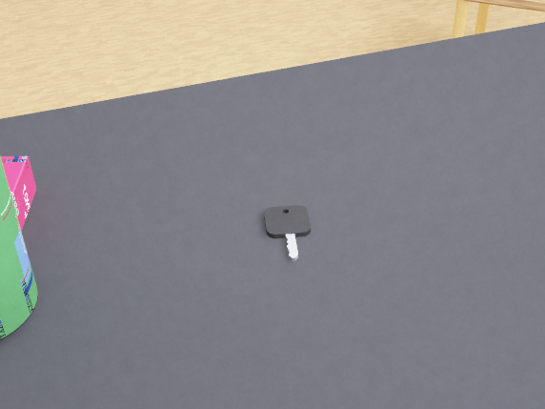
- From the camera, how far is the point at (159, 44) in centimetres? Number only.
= 266.8
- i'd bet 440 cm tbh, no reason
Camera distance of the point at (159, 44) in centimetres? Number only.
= 266.8
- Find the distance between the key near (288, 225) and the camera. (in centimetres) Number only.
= 47
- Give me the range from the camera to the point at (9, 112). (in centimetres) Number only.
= 231.5
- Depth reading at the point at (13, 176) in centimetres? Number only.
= 47.5
